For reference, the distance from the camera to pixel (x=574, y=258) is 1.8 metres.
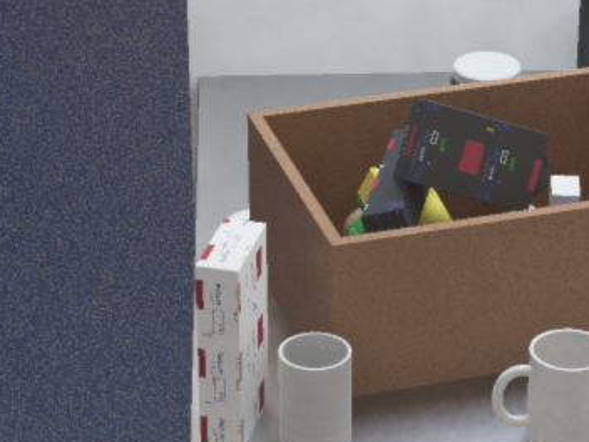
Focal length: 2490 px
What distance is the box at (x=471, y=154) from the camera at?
approx. 1.82 metres
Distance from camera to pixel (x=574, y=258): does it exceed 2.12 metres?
no
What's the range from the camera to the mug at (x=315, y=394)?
approx. 1.71 metres
